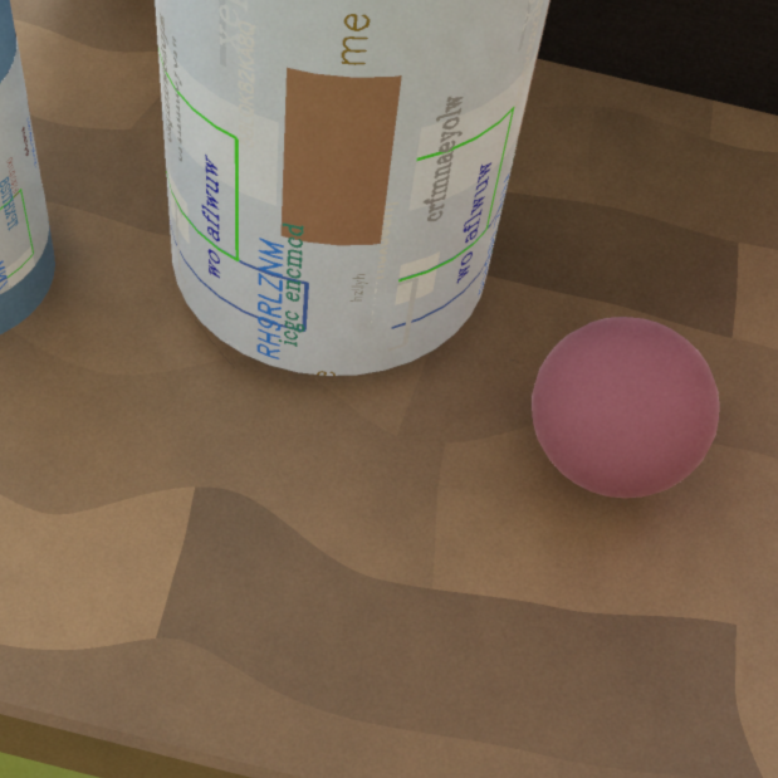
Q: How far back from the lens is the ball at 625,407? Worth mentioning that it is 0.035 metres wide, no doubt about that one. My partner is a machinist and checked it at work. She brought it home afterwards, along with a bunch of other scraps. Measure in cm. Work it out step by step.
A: Physical size ≈ 3.5 cm (given)
Edge pixels: (560, 342), (690, 472)
Apparent size = √((690 − 560)² + (472 − 342)²) = 184 px
Focal length ≈ 1270 px
Distance = focal length × physical size / apparent size = 1270 × 3.5 / 184 = 24.2 cm
